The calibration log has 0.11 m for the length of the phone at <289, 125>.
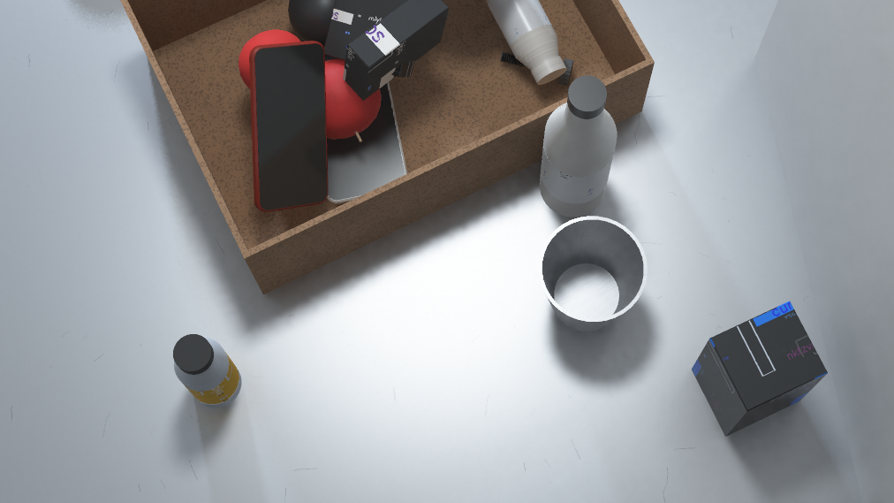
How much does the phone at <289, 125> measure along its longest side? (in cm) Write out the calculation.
Physical span = 11.0 cm (from the question)
So the length is 11.0 cm.
